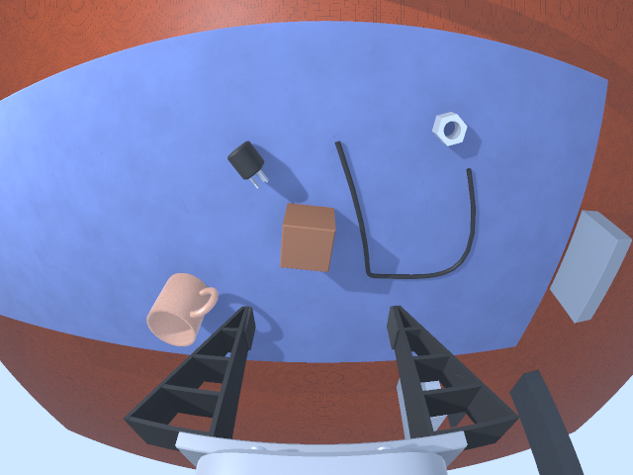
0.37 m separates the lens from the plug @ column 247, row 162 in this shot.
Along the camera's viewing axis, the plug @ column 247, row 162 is 0.37 m out.
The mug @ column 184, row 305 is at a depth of 0.464 m.
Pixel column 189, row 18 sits 1.049 m from the camera.
